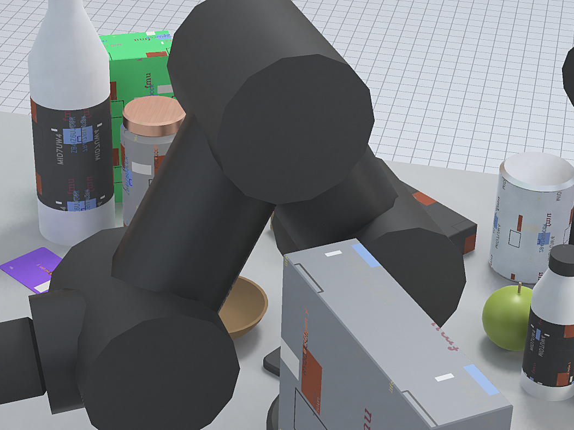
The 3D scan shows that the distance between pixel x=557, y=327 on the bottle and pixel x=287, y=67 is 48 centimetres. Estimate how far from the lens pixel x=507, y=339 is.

147.4 centimetres.

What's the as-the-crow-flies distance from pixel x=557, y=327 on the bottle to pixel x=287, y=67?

According to the information above, 48 centimetres.

